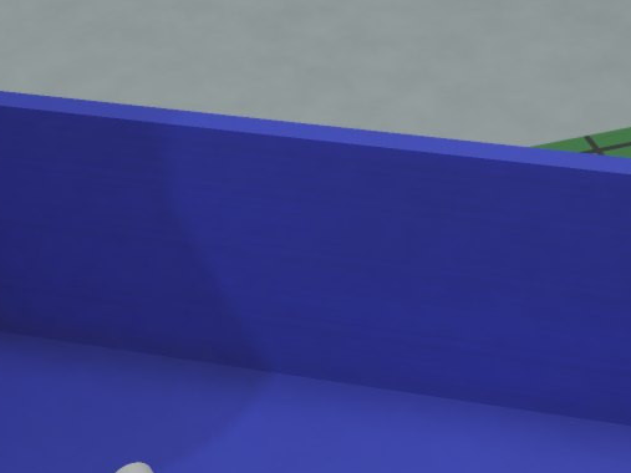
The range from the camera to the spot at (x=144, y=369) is 0.34 m.
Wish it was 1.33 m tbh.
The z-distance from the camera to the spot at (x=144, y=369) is 0.34 m.
